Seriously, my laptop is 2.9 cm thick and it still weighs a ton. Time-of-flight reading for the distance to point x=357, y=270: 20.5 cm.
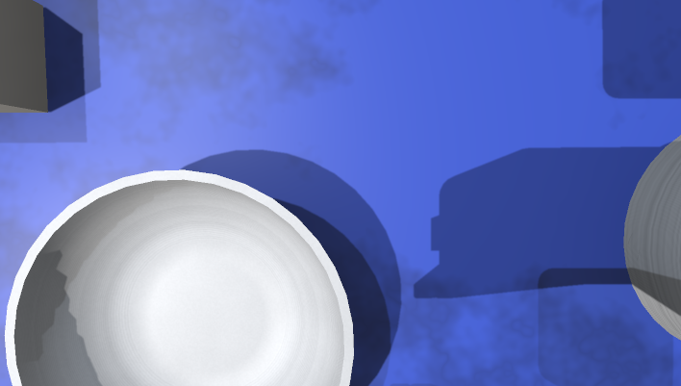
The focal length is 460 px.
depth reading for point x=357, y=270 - 20.5 cm
